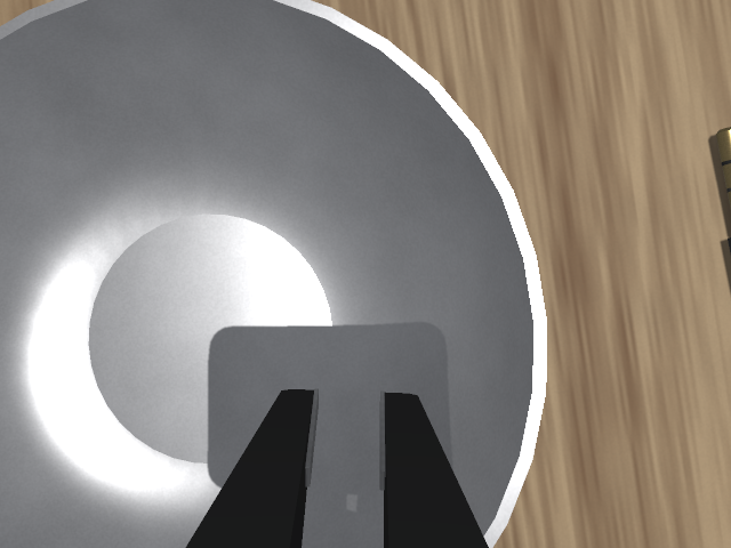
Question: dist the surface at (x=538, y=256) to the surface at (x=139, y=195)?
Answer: Close to 0.119 metres.

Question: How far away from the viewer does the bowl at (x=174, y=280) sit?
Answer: Roughly 0.235 metres from the viewpoint.

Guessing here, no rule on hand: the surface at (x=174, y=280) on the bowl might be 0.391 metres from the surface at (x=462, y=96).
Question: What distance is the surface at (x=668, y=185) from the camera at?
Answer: It's about 0.233 metres away.

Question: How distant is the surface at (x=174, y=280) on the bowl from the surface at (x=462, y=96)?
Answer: My estimate is 0.101 metres.

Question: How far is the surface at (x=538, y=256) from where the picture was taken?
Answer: Somewhere near 0.234 metres.

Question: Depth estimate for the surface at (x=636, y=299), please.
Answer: I'd say 0.232 metres.

